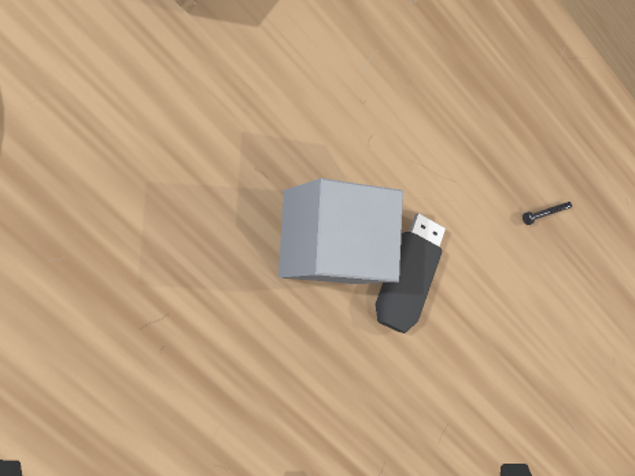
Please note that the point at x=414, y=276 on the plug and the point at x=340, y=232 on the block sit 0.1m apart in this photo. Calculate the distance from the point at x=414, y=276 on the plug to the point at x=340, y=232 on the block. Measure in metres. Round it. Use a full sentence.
The segment joining the point at x=414, y=276 on the plug and the point at x=340, y=232 on the block has a length of 0.1m.
